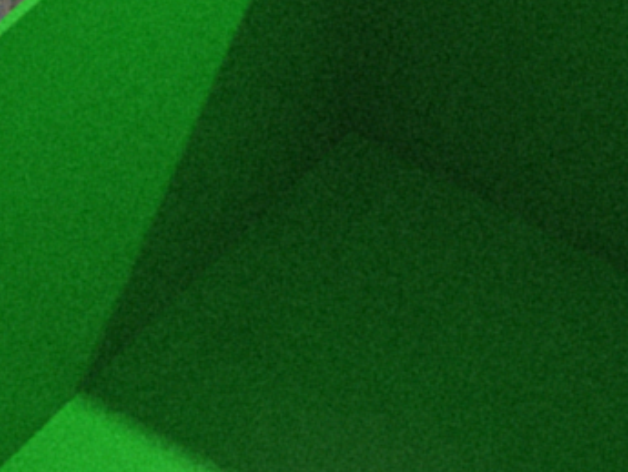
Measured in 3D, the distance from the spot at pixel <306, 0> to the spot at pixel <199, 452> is 0.18 meters.
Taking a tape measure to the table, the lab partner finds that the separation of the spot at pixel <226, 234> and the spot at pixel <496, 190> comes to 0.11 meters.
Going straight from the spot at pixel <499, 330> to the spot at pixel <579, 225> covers 0.06 meters.
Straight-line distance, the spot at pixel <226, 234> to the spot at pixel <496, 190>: 0.11 meters.
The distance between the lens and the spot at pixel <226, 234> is 2.04 meters.
